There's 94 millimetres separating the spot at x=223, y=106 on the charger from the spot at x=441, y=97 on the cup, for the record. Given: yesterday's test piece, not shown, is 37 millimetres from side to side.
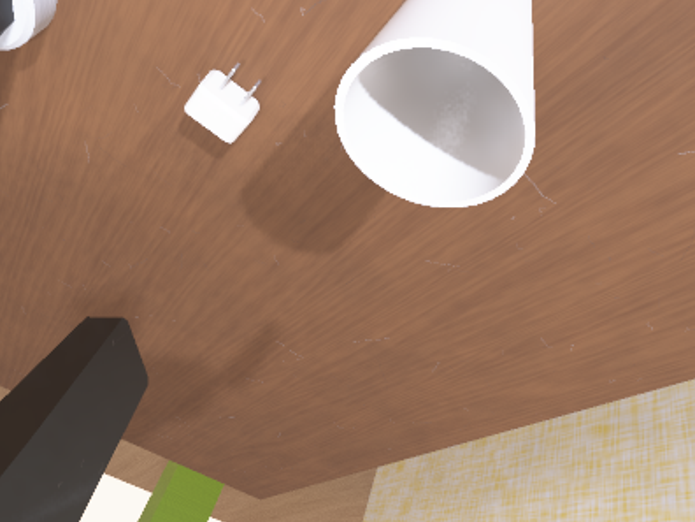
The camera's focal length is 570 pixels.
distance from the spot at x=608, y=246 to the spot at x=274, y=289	194 millimetres.
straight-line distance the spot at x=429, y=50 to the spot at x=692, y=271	156 millimetres.
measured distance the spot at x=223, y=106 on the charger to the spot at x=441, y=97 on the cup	94 millimetres.
